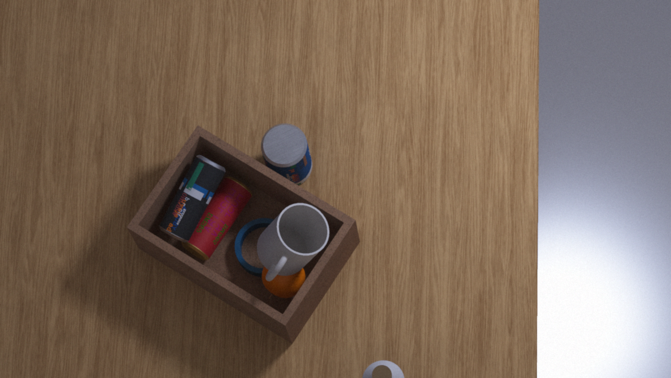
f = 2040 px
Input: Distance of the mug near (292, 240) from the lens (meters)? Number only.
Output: 3.22
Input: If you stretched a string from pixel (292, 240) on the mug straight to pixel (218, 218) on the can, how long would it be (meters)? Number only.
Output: 0.14
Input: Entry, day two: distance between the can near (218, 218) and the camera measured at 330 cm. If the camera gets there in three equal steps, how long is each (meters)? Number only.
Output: 1.1
